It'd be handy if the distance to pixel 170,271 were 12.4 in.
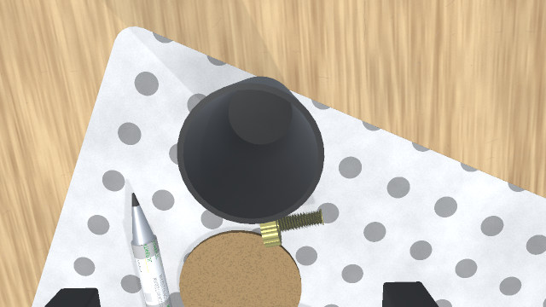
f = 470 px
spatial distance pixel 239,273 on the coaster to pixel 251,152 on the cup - 4 in.
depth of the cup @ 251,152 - 12.3 in.
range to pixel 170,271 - 14.2 in.
